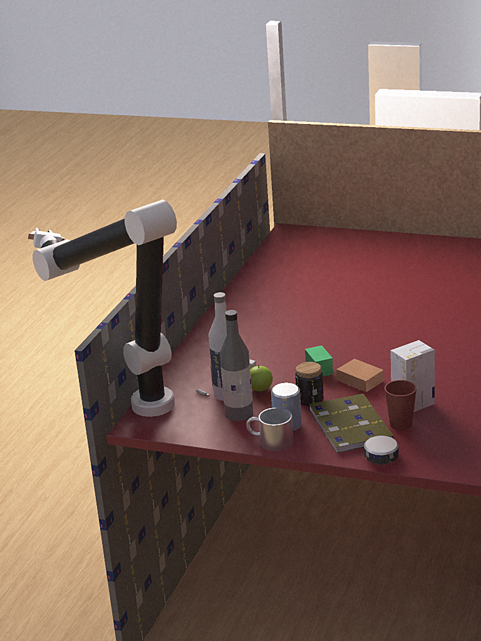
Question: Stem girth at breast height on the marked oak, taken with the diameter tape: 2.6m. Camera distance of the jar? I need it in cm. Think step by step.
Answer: True span ≈ 11.1 cm
Edge pixels: (307, 361), (311, 403)
Span in the image = √((311 - 307)² + (403 - 361)²) = 42 px
Focal length ≈ 1290 px
Distance from the camera = focal length × true span / span in the image = 1290 × 11.1 / 42 = 340.9 cm
